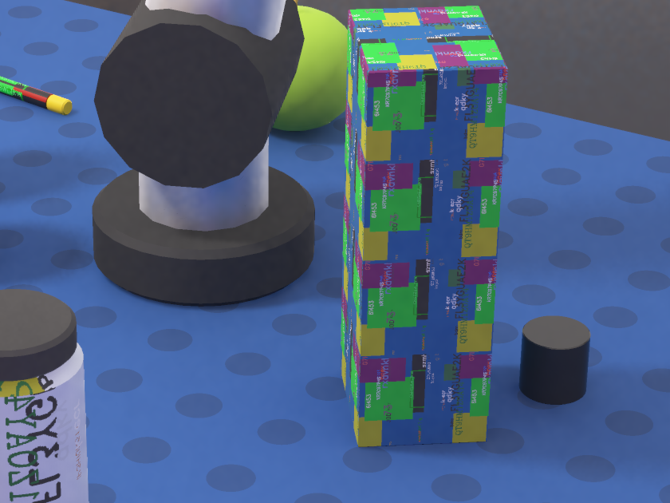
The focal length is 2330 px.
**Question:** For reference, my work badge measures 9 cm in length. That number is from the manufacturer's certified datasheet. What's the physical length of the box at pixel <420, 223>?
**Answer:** It comes to about 21.4 cm.

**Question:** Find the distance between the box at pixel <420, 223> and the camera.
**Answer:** Roughly 109.5 cm.

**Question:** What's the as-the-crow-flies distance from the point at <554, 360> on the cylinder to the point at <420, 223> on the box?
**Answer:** 12.8 cm

